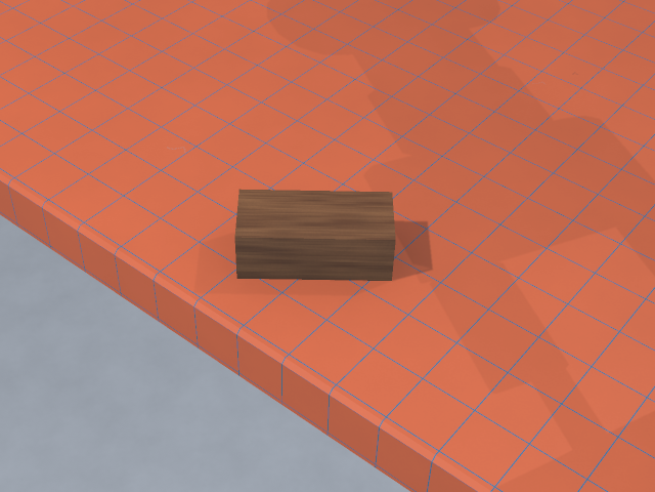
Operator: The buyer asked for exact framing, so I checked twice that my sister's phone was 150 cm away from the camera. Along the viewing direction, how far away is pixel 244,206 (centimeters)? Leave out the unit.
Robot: 43.4
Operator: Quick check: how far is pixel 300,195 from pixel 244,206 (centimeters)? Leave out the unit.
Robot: 2.5
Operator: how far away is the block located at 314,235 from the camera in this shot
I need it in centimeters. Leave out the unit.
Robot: 42.2
